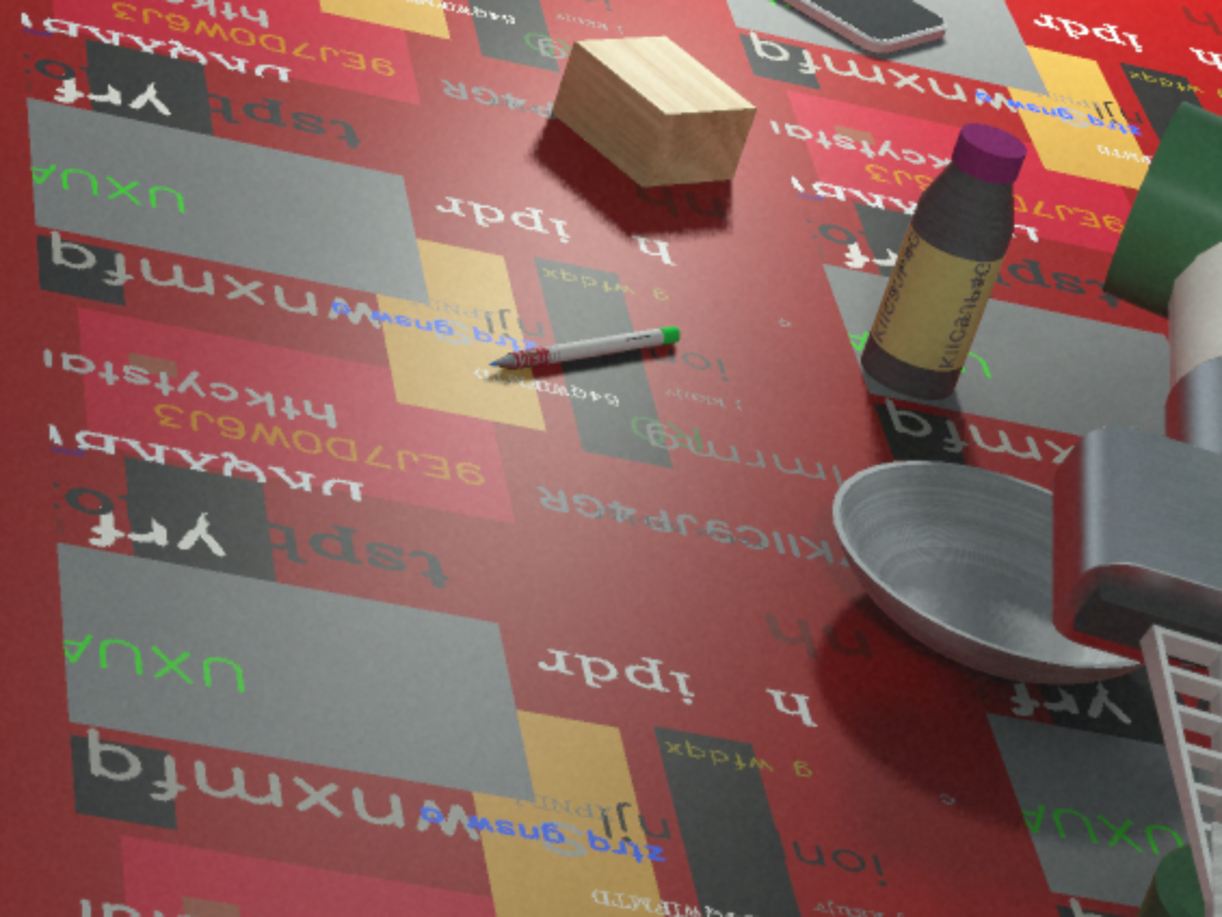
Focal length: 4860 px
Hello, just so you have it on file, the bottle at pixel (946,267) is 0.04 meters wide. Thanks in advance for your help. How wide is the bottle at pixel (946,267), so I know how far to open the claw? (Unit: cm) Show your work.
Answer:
Physical span = 4.0 cm, as given
So the width is 4.0 cm.
